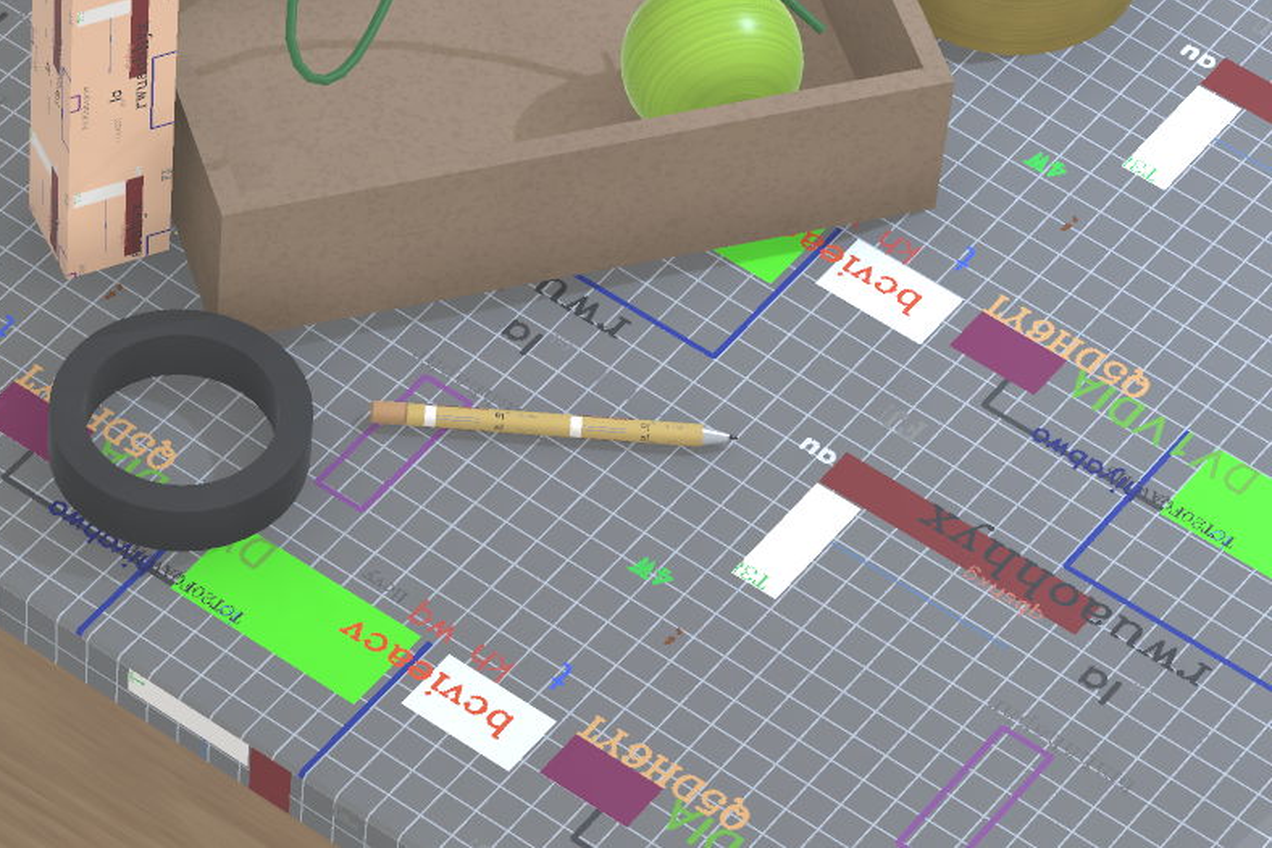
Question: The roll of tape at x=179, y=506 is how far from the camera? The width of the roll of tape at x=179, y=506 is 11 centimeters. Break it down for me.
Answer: Physical size ~ 11.0 cm (your figure)
Endpoints: (49, 430), (312, 430)
Apparent size = 312 - 49 = 263 px
Focal length ~ 7080 px
Depth = focal length * physical size / apparent size = 7080 * 11.0 / 263 = 296.1 cm
